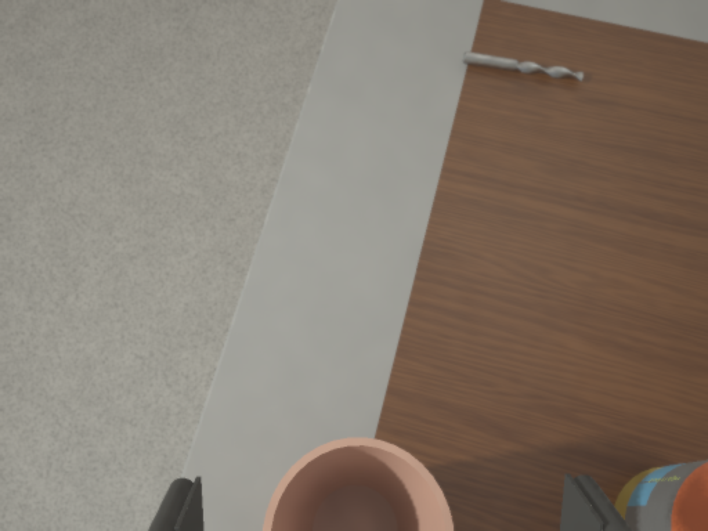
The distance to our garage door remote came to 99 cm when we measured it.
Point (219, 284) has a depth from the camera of 110 cm.
